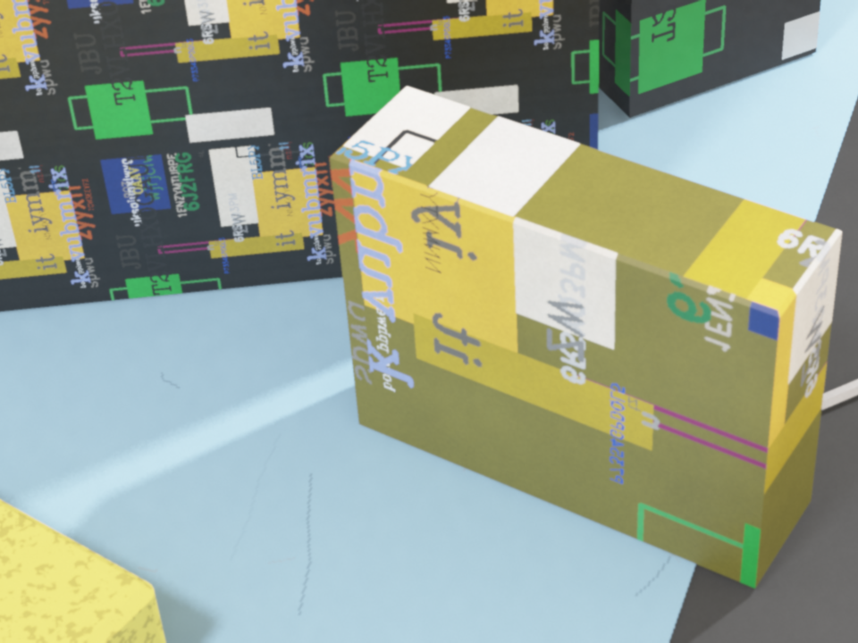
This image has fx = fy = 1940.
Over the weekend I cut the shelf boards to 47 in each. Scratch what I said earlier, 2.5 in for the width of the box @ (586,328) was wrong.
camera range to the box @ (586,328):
13.9 in
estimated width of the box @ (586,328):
3.8 in
